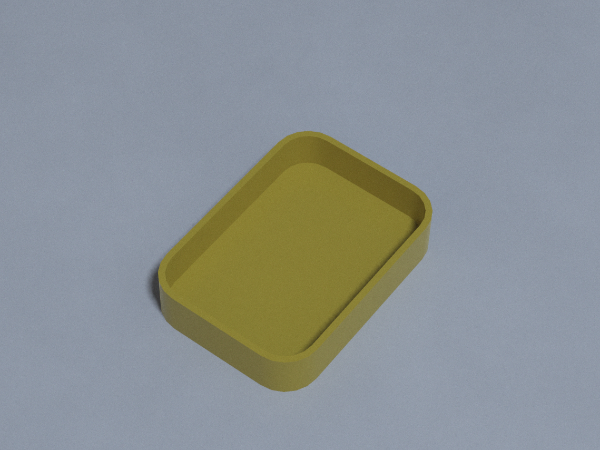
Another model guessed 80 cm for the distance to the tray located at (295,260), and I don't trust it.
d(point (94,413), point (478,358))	13.2 cm
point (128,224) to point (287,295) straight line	6.6 cm
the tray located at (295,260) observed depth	62.3 cm
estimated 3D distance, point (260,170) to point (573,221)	11.5 cm
